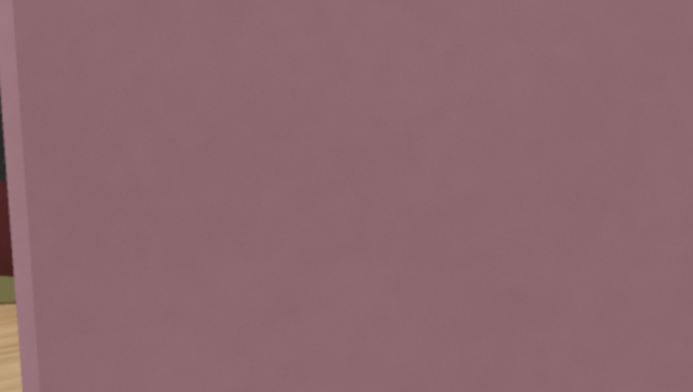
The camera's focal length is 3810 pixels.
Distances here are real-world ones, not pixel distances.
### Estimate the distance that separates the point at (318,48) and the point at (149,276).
7.9 centimetres

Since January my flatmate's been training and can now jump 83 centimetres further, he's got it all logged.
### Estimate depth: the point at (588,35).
108.1 centimetres

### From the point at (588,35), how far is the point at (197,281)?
13.2 centimetres

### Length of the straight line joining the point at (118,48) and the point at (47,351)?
8.9 centimetres

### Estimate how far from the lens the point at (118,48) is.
103.2 centimetres

